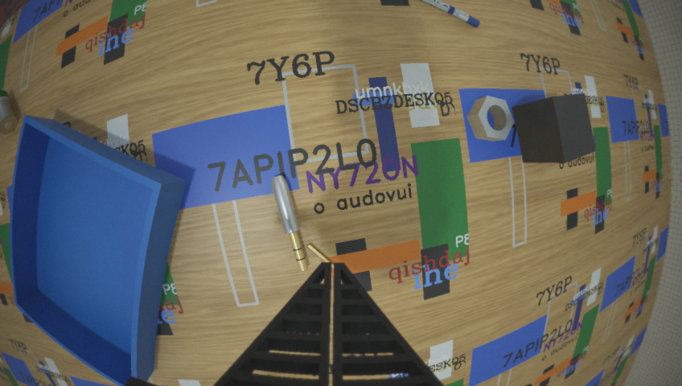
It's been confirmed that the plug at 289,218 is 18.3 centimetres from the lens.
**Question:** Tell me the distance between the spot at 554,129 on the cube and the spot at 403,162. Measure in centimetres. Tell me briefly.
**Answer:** I get 12.3 centimetres.

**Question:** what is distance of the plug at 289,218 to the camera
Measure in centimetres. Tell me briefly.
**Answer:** According to the information above, 18.3 centimetres.

